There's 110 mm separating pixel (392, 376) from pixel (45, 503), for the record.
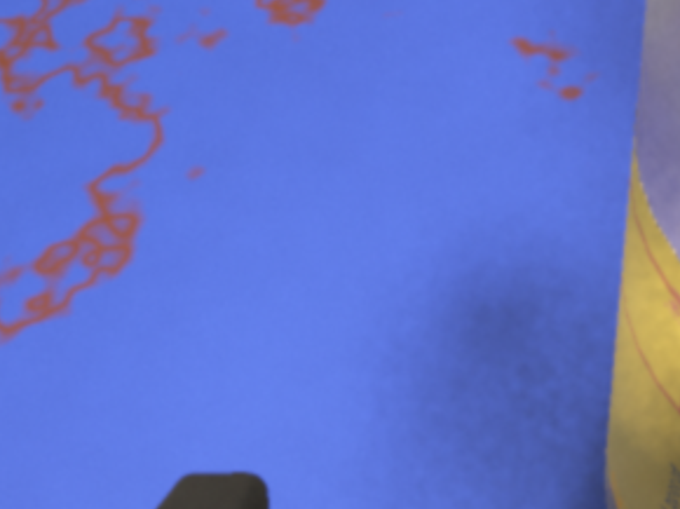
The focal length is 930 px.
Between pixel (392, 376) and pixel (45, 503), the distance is 110 mm.
